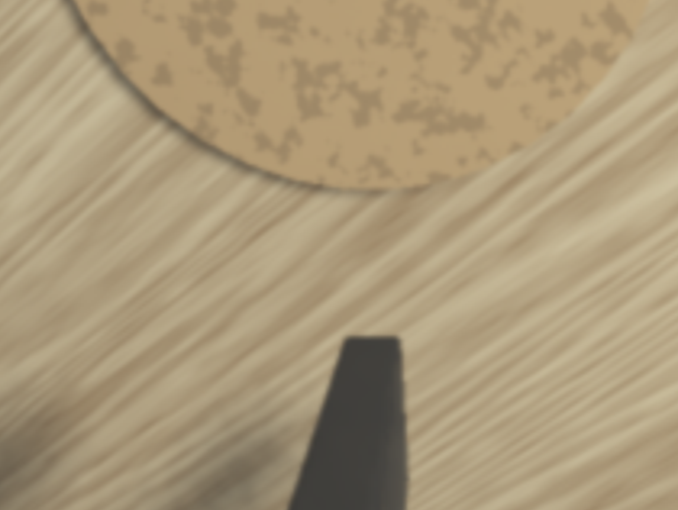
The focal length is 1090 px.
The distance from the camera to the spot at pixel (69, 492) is 23 centimeters.
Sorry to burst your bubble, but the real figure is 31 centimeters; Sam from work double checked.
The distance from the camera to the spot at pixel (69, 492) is 31 centimeters.
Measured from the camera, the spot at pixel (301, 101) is 24 centimeters away.
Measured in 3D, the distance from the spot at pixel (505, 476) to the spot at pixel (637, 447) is 3.6 centimeters.
